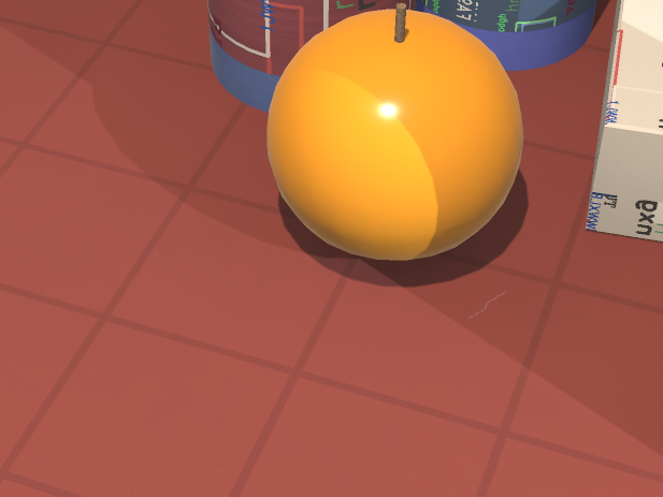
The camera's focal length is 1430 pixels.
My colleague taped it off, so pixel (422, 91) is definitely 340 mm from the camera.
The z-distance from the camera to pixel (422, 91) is 340 mm.
